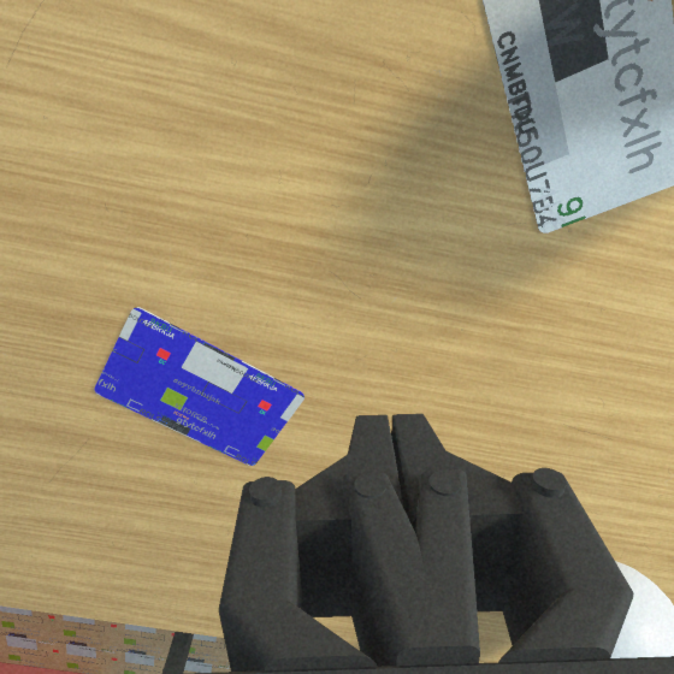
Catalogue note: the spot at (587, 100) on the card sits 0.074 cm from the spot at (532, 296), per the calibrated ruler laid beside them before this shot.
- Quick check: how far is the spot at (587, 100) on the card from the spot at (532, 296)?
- 0.074 cm can't be right. It looks like about 0.074 meters.
